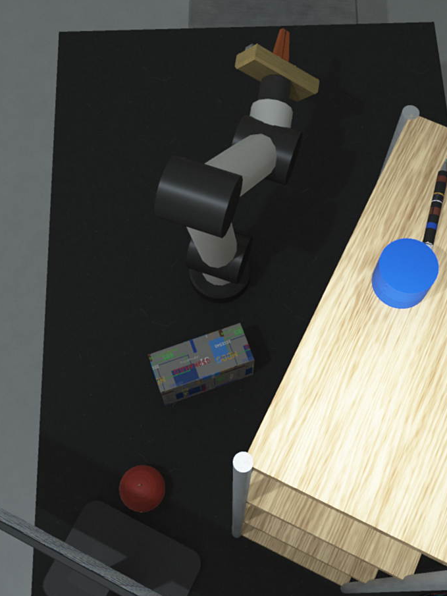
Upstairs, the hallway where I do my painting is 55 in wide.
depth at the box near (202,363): 53.3 in
